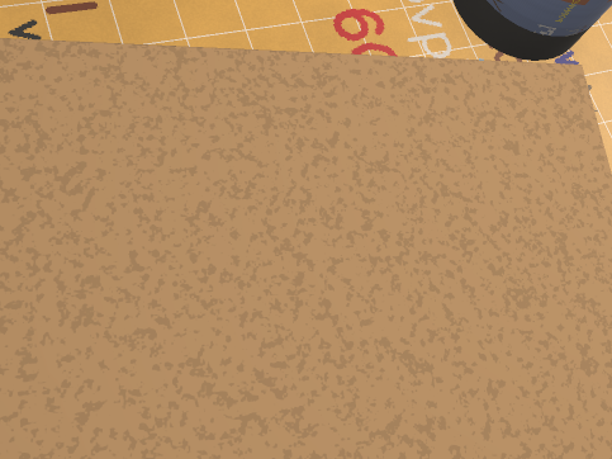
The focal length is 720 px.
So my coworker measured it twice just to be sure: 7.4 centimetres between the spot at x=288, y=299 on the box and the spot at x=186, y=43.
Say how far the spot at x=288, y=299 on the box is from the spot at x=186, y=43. The distance from the spot at x=288, y=299 on the box to the spot at x=186, y=43 is 7.4 centimetres.
